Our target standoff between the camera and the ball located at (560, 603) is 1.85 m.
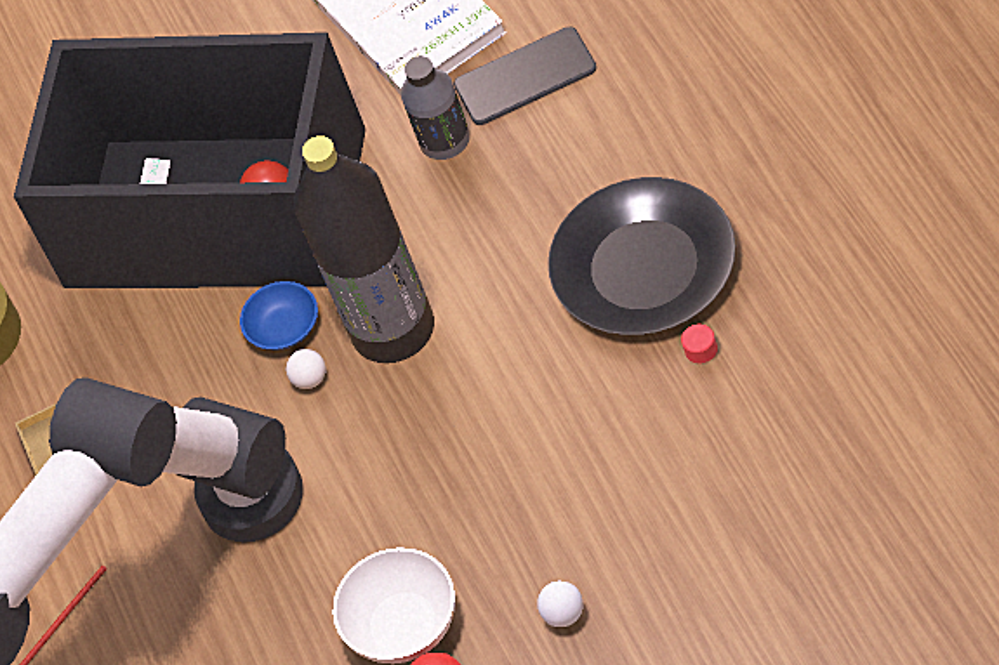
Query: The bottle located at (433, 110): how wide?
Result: Around 0.05 m
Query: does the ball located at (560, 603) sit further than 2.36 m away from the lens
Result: Yes
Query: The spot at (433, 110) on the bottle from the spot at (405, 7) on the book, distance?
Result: Around 0.21 m
